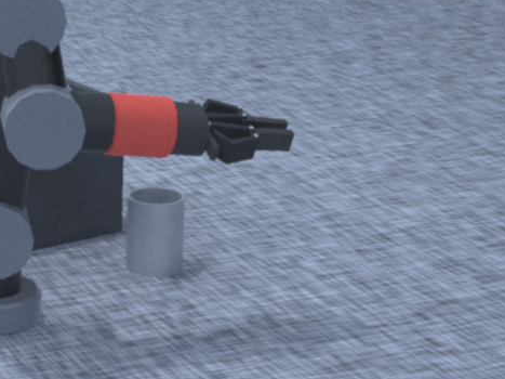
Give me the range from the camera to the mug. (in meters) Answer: approximately 2.01 m
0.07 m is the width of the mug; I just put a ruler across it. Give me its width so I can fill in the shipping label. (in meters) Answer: 0.07 m
